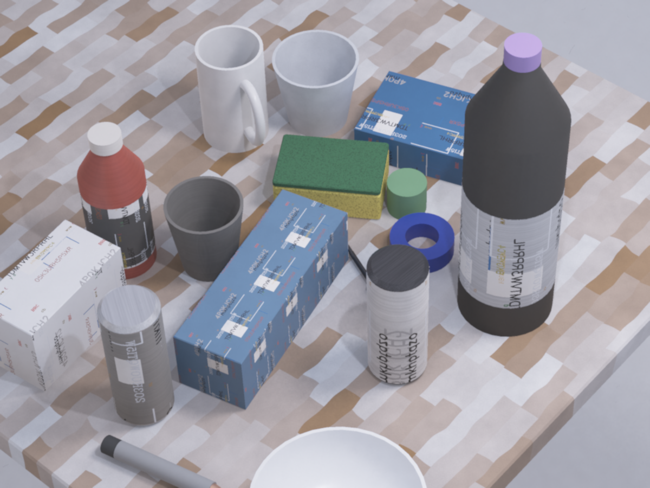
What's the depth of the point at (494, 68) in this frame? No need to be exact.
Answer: Roughly 1.8 meters.
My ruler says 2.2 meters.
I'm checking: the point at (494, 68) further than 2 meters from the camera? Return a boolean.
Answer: True
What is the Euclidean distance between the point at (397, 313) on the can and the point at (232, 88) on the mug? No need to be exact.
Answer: Roughly 0.4 meters.
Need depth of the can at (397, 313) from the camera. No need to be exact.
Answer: Roughly 1.8 meters.
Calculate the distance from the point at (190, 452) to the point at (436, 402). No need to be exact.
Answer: Roughly 0.3 meters.
